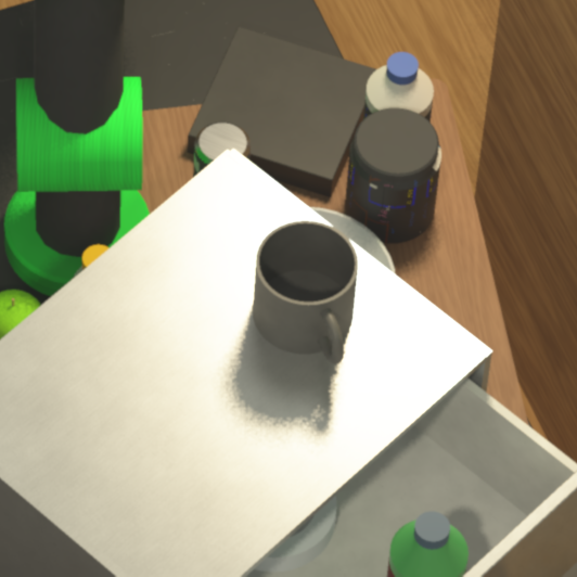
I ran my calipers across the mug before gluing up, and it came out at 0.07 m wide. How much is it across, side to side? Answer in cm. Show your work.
Real size = 7.0 cm (from the question)
So the width is 7.0 cm.
